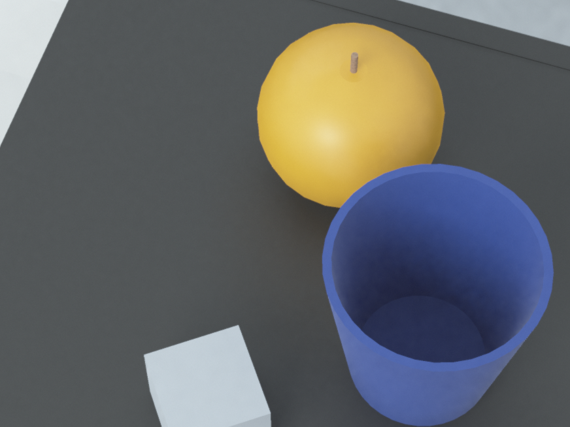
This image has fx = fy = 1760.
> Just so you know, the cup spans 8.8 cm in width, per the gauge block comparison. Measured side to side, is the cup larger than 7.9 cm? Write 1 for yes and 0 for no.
1
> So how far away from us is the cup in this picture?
76.5 cm
